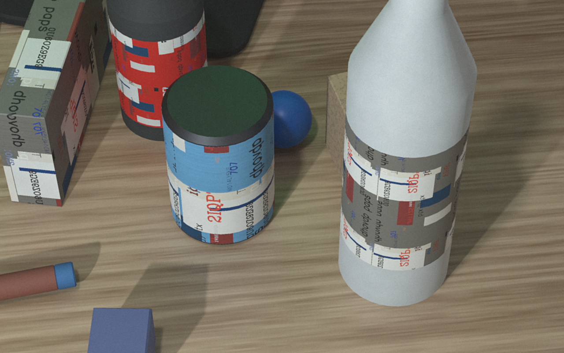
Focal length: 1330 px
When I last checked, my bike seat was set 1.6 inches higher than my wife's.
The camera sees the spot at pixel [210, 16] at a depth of 42.1 inches.
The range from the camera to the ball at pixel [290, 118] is 37.8 inches.
